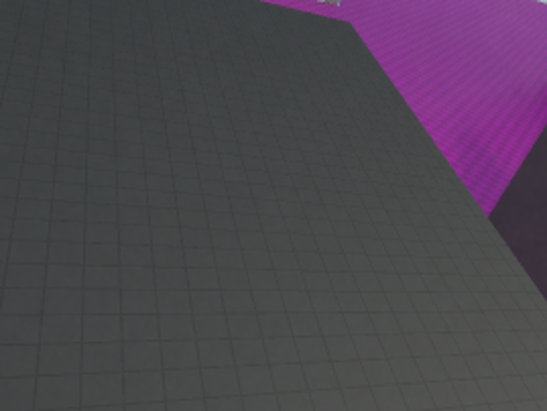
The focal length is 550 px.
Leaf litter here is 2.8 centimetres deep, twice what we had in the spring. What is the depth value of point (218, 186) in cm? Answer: 34.8
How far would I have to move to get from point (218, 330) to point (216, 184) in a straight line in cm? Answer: 11.7
